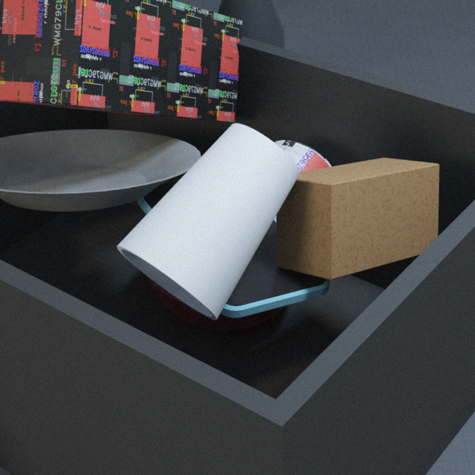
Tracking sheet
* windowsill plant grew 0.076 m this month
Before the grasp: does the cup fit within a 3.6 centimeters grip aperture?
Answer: no
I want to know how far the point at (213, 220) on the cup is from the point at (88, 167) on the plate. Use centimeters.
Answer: 20
